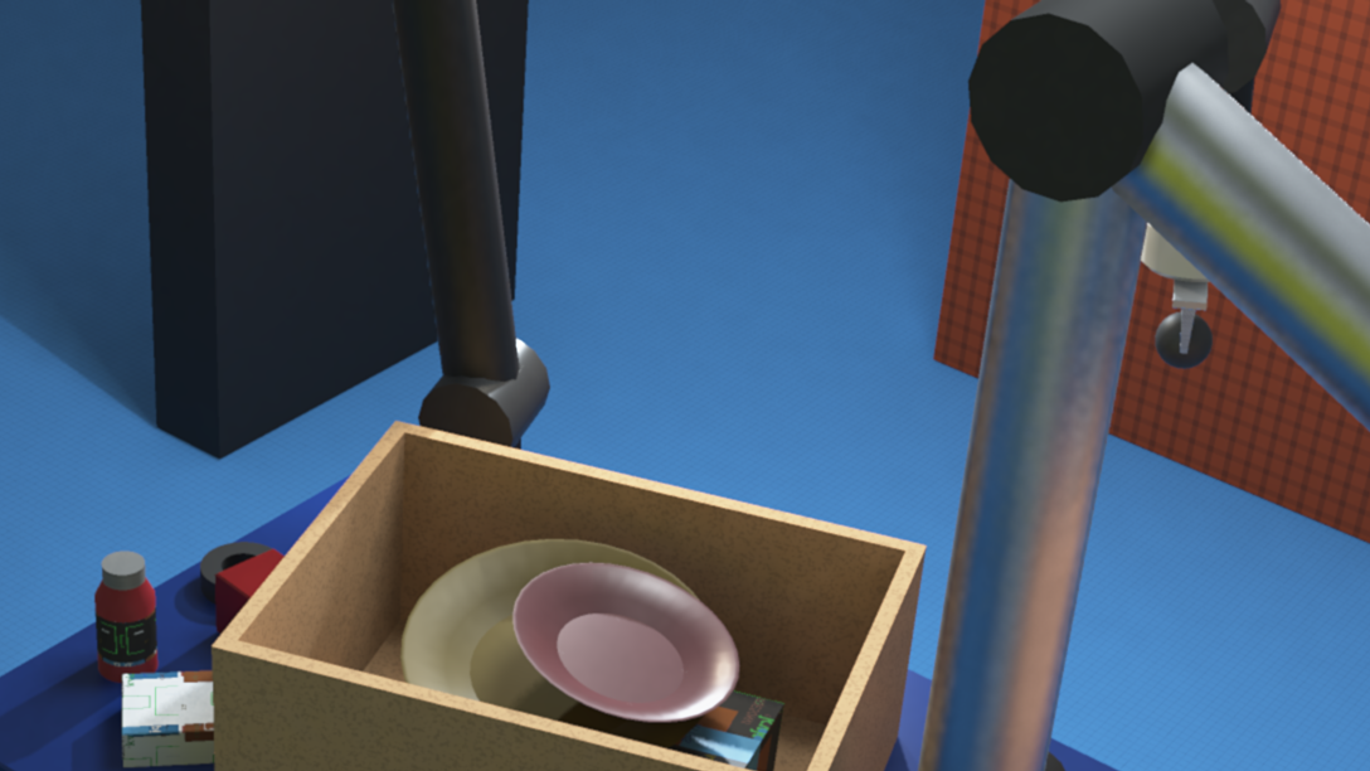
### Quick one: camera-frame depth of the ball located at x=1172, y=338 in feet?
6.1

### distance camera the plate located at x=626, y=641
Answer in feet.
6

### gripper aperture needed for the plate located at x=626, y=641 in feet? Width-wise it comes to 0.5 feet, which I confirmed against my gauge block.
0.5

